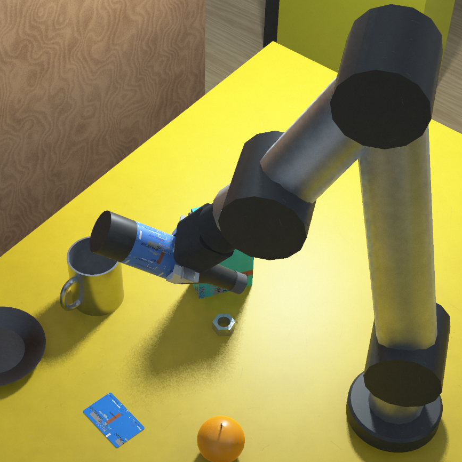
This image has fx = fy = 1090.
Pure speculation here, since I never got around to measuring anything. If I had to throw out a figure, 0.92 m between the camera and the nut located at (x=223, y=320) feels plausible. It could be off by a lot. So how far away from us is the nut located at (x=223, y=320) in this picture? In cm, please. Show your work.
True span ≈ 3.6 cm
Edges: (212, 324), (235, 324)
Span in the image = 235 - 212 = 23 px
Distance = focal length · true span / span in the image = 1090 · 3.6 / 23 = 170.6 cm
